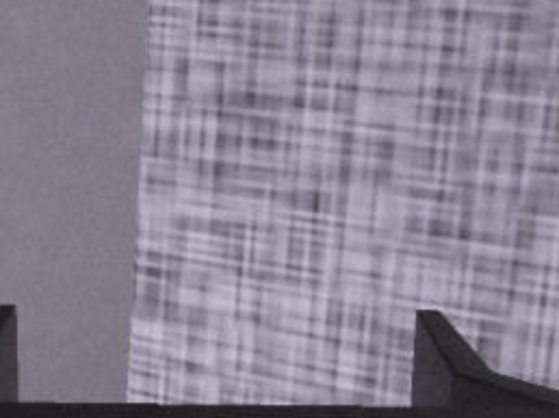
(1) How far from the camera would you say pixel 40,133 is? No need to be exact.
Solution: roughly 51 inches
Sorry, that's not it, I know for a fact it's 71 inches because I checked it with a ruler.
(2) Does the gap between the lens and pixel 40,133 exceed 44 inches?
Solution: yep
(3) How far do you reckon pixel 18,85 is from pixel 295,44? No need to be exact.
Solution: roughly 64 inches
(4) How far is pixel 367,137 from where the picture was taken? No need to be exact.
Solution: roughly 11 inches
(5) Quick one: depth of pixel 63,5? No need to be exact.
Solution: roughly 68 inches
